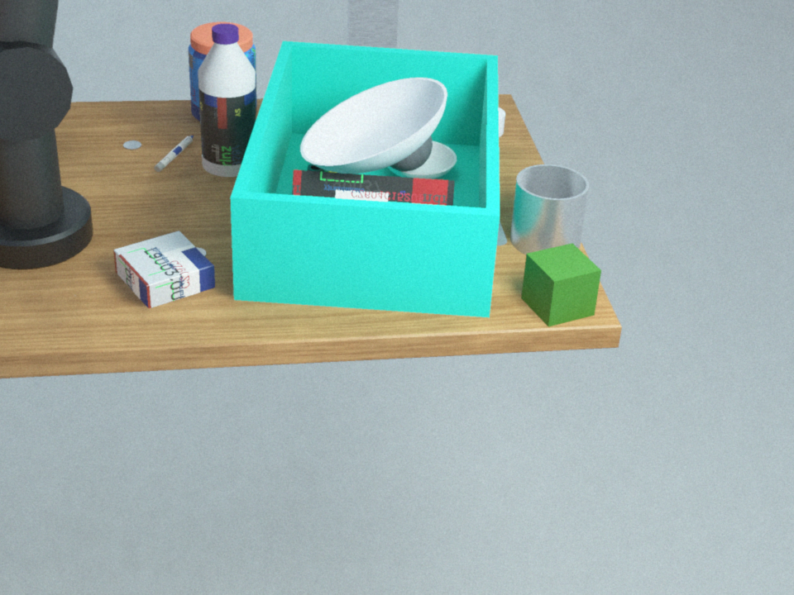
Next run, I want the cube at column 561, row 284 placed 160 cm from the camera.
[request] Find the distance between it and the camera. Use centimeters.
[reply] 129 cm.
